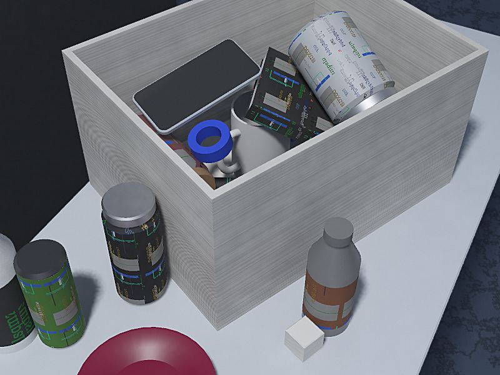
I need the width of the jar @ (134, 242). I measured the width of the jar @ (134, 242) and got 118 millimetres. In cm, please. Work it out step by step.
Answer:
Real size = 11.8 cm (from the question)
There's nothing to calculate: the width is 11.8 cm.
